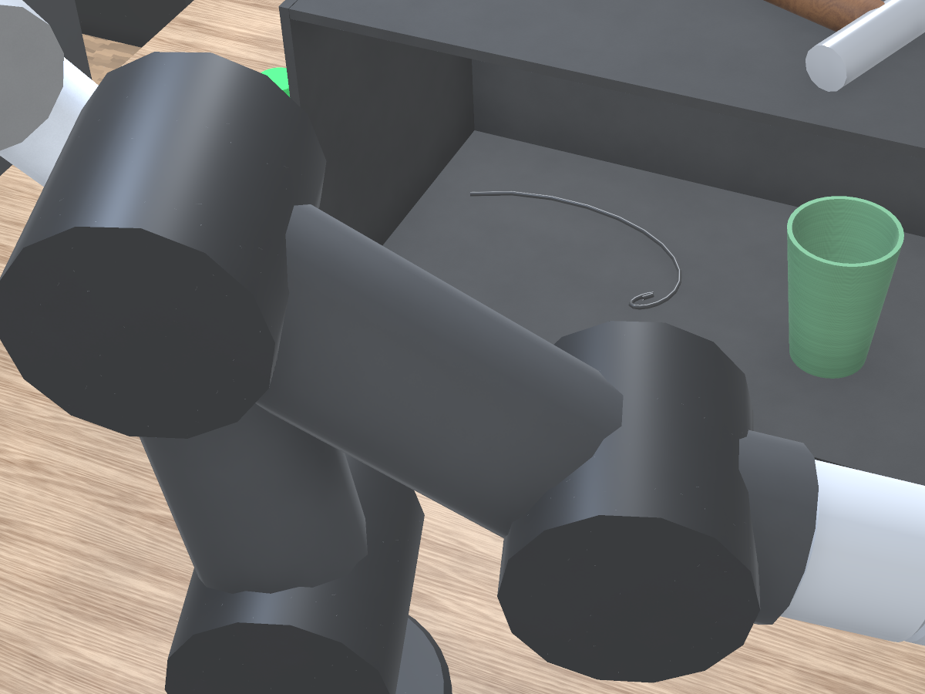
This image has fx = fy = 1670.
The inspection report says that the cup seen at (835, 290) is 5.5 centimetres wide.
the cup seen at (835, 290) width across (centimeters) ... 5.5
